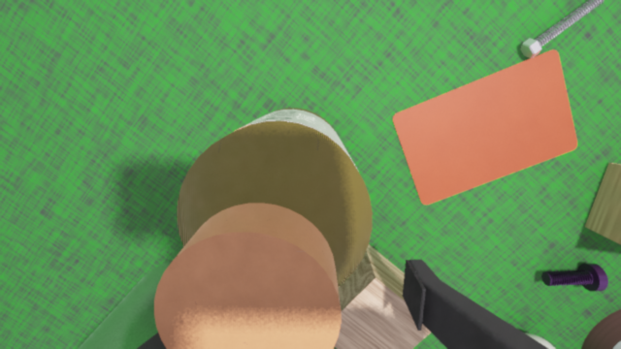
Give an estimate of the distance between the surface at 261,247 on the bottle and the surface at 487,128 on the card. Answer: 6.3 inches.
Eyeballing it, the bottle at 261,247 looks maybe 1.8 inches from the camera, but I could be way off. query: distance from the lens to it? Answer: 1.9 inches.
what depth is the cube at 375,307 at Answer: 6 inches.
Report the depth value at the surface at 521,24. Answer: 6.2 inches.
